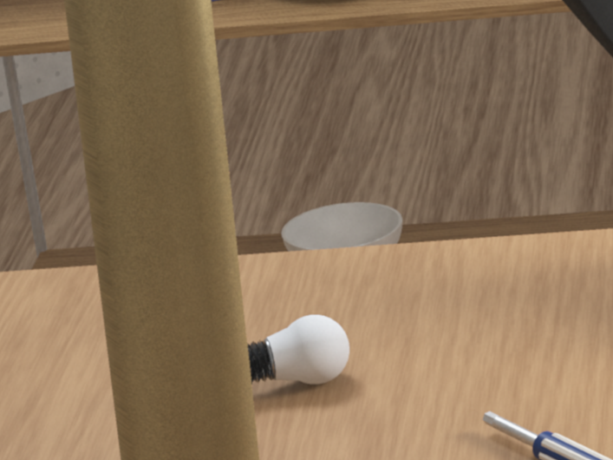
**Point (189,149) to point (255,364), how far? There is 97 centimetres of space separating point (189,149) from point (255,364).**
97 centimetres.

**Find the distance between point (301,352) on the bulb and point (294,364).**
1 centimetre.

